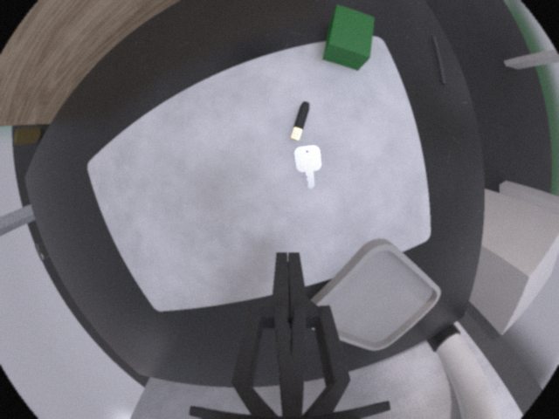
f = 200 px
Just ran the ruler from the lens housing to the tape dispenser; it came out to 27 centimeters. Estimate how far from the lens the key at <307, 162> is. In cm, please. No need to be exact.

21

